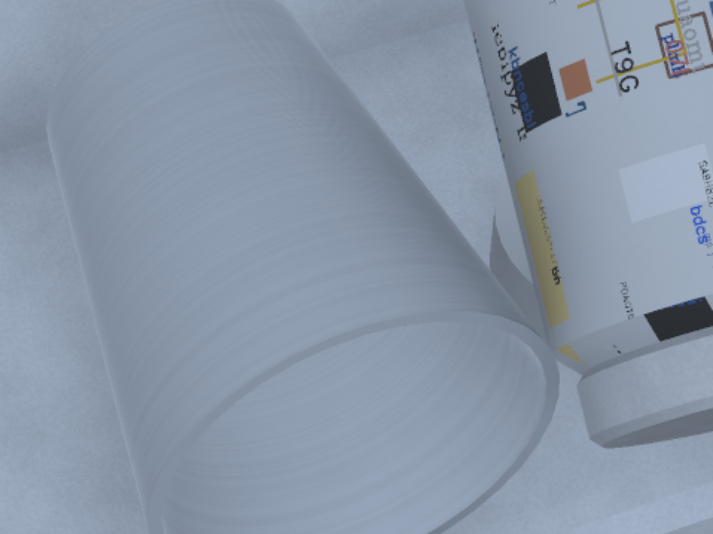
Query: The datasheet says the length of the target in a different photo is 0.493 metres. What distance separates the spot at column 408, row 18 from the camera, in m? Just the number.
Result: 0.666
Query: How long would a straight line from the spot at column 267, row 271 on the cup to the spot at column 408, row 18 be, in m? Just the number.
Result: 0.164
